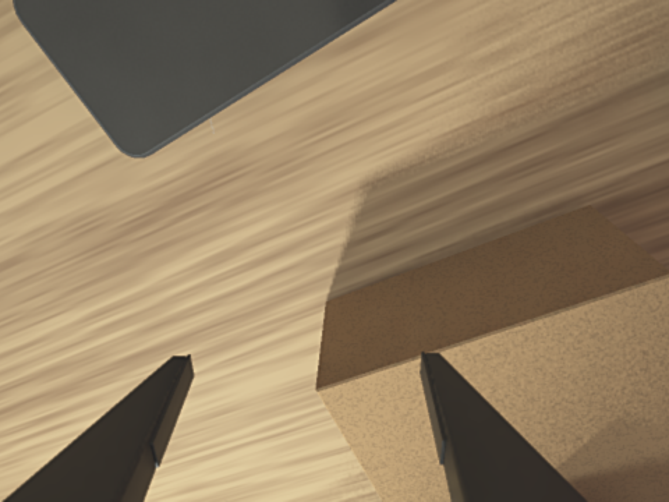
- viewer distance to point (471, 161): 0.207 m
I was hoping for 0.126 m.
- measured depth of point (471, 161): 0.207 m
